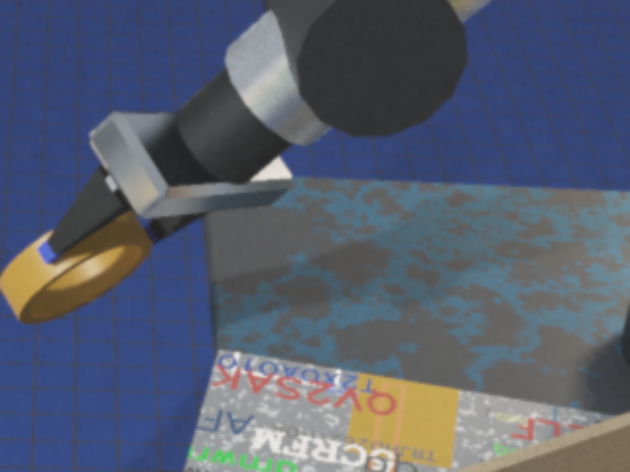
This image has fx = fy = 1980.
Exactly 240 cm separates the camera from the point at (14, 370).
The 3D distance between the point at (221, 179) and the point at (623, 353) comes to 36 cm.
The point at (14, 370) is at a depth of 240 cm.
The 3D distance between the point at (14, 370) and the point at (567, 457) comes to 136 cm.
